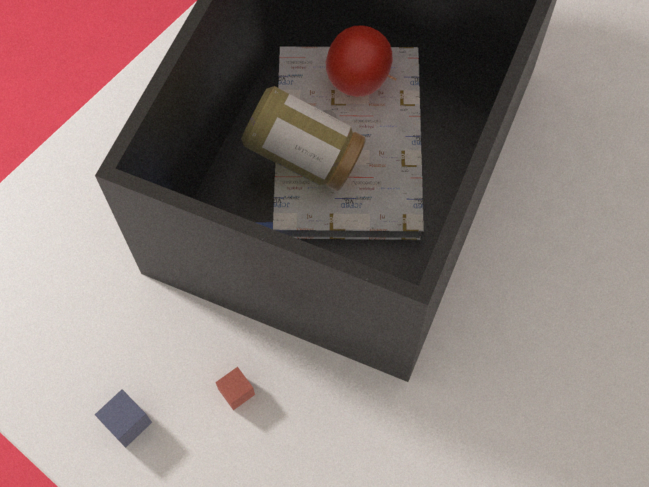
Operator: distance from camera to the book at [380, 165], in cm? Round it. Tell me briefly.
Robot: Looks like 104 centimetres.
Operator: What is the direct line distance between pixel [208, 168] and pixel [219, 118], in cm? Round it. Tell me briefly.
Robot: About 6 centimetres.
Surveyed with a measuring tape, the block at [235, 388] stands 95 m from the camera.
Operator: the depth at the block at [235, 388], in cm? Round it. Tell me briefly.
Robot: That 95 m doesn't fit this picture. I'd estimate 95 centimetres.
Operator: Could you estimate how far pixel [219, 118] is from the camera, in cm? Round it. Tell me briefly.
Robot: Approximately 104 centimetres.
